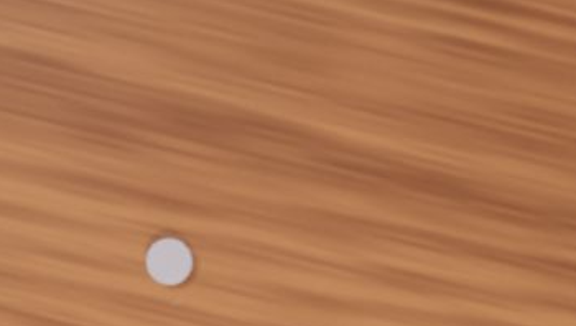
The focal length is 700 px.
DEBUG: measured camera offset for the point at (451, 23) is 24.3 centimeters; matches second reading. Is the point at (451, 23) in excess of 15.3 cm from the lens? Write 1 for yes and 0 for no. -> 1
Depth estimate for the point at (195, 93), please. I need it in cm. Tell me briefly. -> Depth: 23.9 cm.
